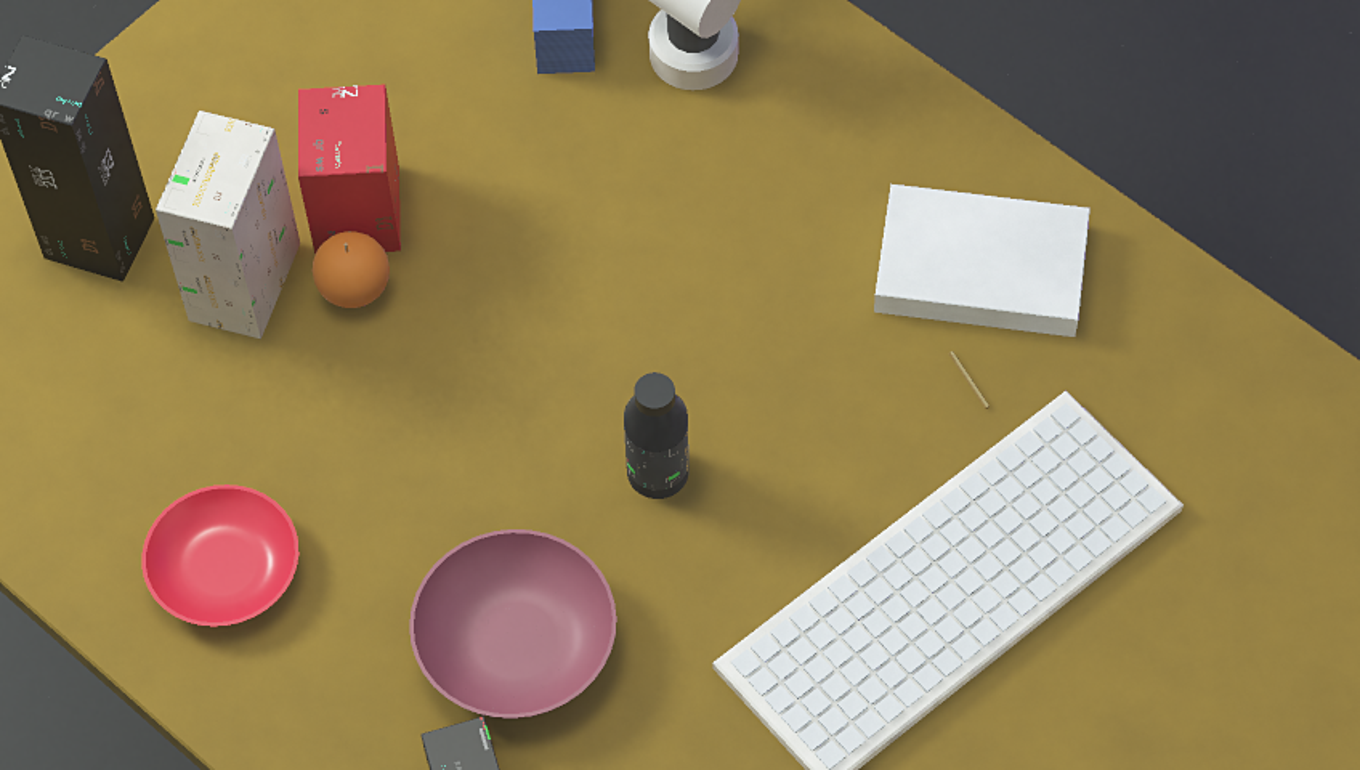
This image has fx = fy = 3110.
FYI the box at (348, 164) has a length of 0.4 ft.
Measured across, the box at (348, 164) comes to 0.3 ft.
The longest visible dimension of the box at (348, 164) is 0.4 ft.
